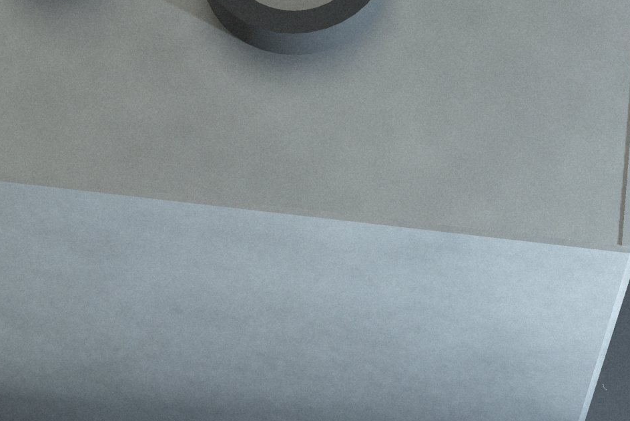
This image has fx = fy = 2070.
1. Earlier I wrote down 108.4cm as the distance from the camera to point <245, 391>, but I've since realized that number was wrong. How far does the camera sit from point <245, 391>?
It's roughly 137.5cm from the lens.
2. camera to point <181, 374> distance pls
Close to 136cm.
